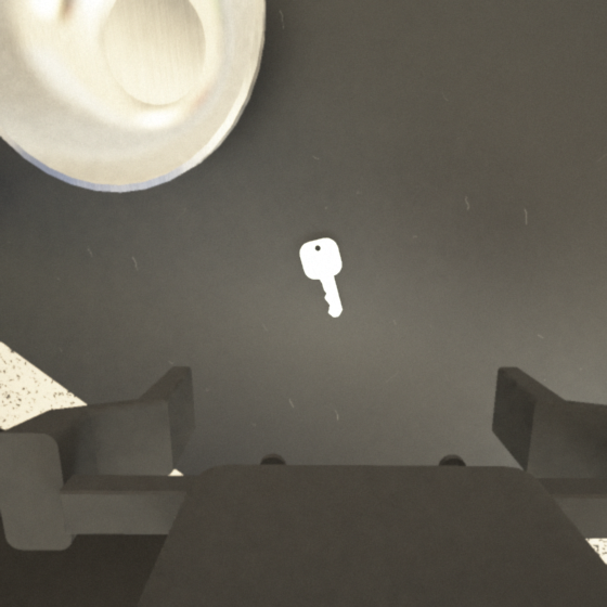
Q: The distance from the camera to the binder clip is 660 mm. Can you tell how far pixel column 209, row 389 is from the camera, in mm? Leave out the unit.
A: 276
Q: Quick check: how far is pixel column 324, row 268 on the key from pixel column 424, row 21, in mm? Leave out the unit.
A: 125
